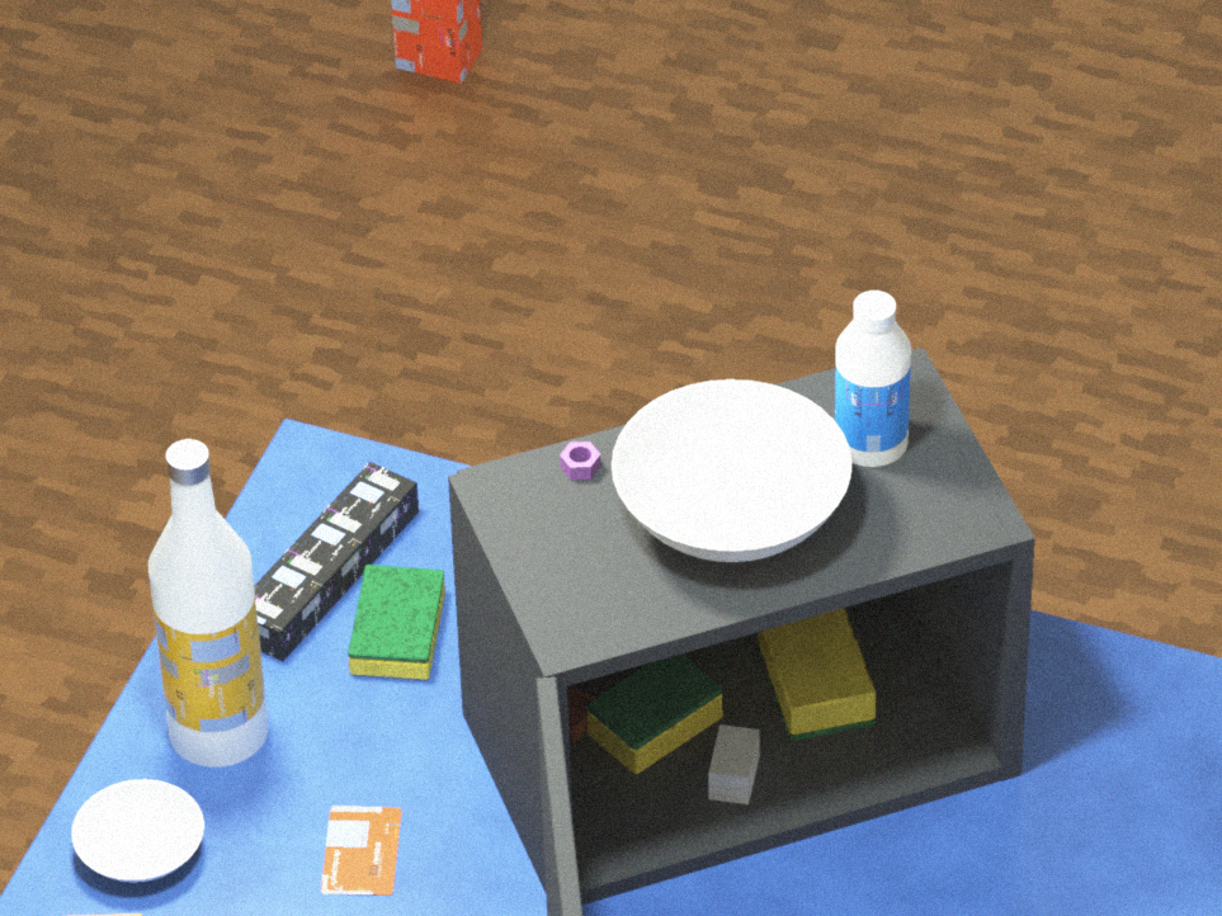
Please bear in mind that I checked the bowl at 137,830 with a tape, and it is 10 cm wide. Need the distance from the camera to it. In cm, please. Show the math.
True size ≈ 10.0 cm (given)
Opposite edges: (72, 830), (202, 830)
Apparent size = 202 − 72 = 130 px
Focal length ≈ 5040 px
Distance = focal length × true size / apparent size = 5040 × 10.0 / 130 = 387.7 cm
